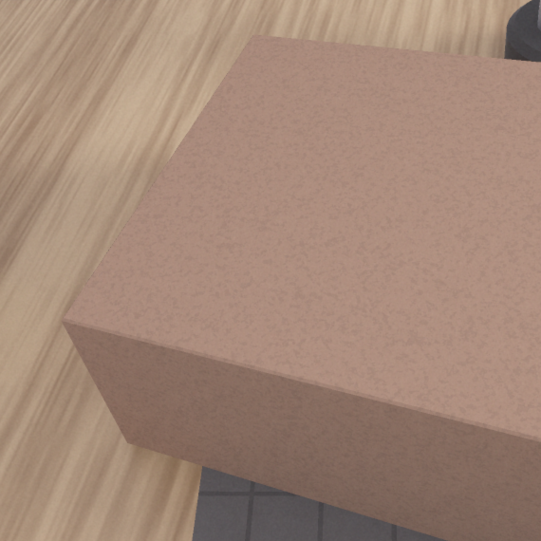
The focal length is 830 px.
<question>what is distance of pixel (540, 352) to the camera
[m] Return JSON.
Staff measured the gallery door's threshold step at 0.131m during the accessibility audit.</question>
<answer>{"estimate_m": 0.24}</answer>
